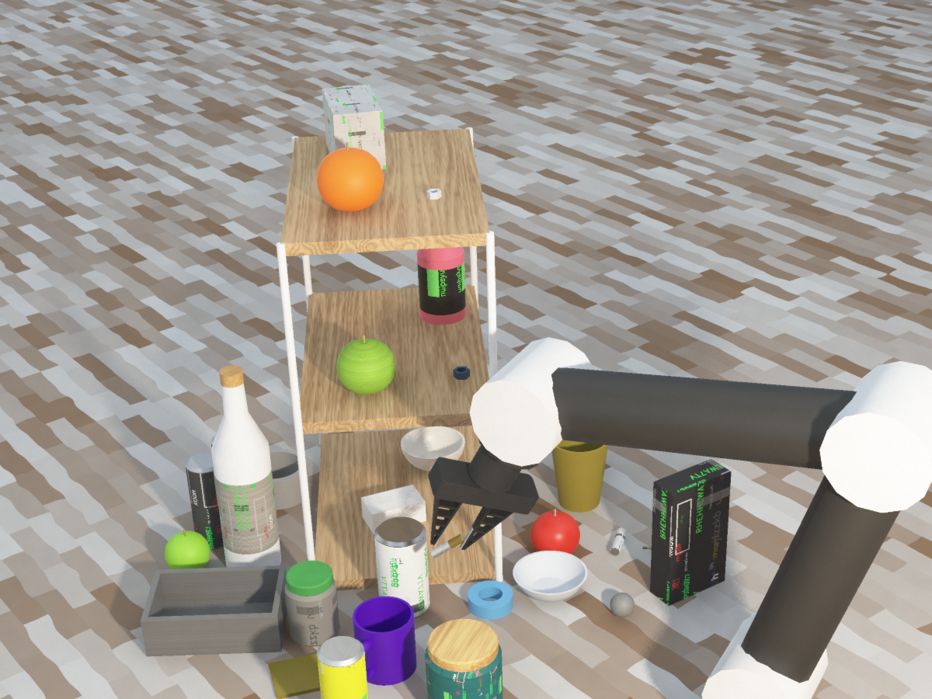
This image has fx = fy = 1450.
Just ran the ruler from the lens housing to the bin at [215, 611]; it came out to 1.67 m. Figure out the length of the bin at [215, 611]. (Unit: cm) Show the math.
Depth = 167.0 cm (given)
Opposite edges: (142, 613), (286, 608)
Apparent span = √((286 - 142)² + (613 - 608)²) = 144 px
True span = depth × apparent span / focal length = 167.0 × 144 / 1450 = 16.6 cm
